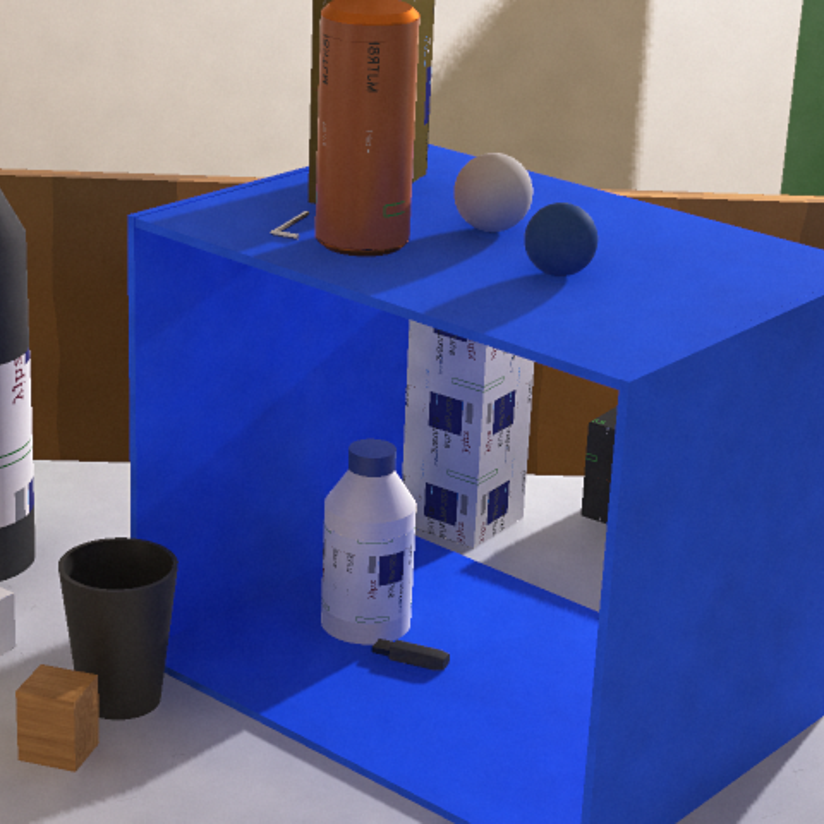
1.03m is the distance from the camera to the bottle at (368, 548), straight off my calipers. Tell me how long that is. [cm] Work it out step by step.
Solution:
Depth: about 103.0 cm (from the question)
Endpoints: (365, 643), (371, 440)
Size in the image = sqrt((371 - 365)^2 + (643 - 440)^2) = 203 px
Focal length: about 2080 px
True size = depth * size in the image / focal length = 103.0 * 203 / 2080 = 10.1 cm
